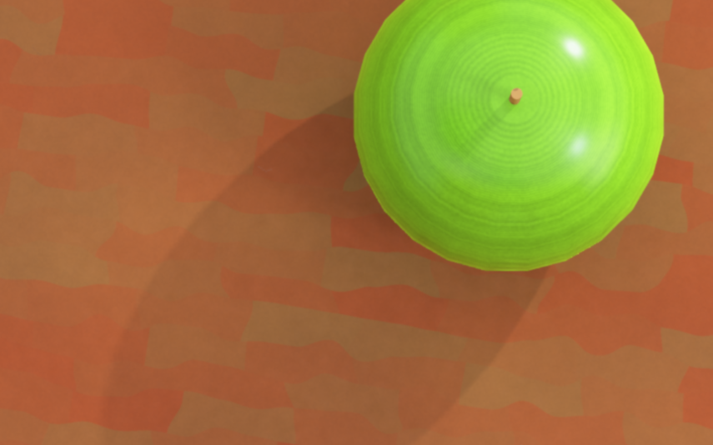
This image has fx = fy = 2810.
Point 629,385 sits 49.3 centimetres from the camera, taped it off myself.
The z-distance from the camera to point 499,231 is 45.5 centimetres.
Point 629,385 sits 49.3 centimetres from the camera.
